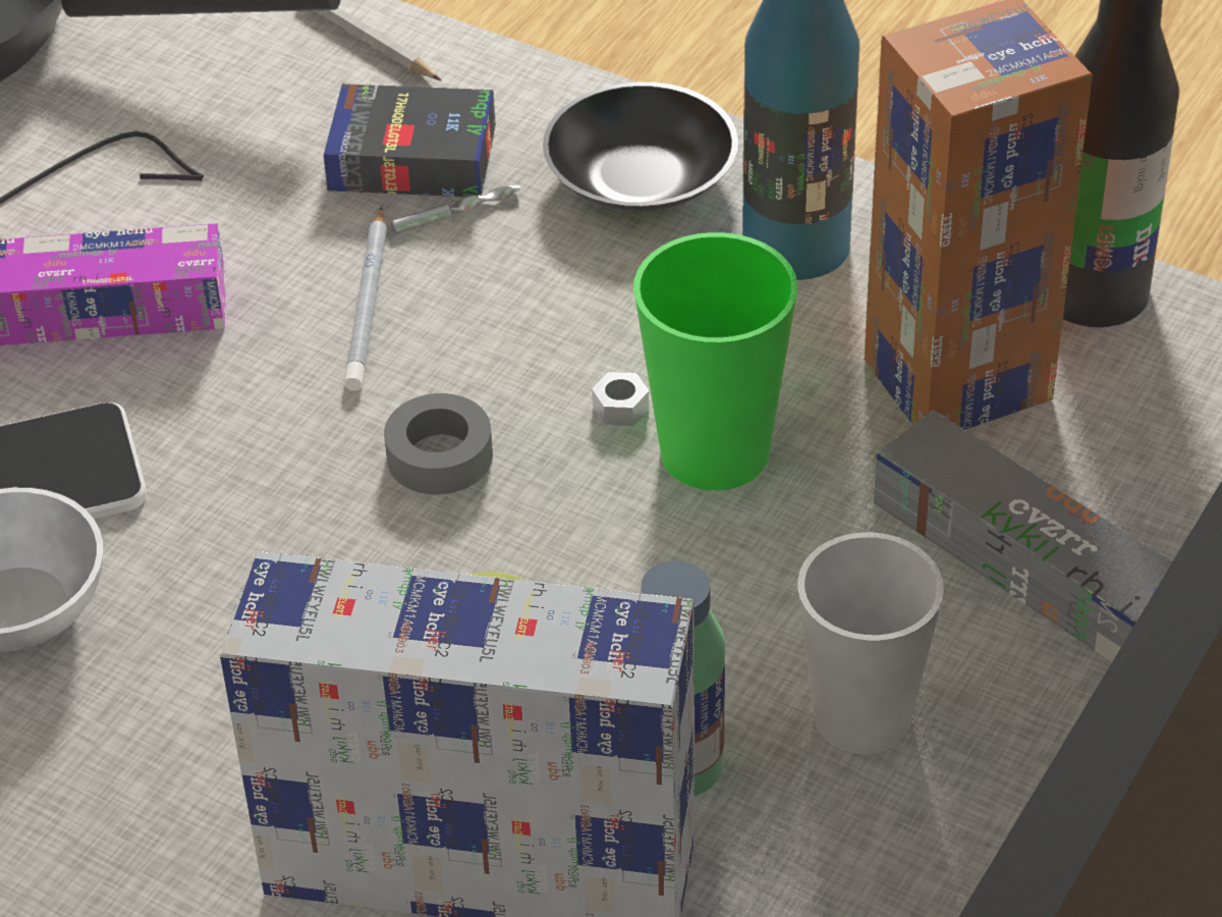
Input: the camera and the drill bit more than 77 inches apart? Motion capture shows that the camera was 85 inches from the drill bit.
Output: Yes
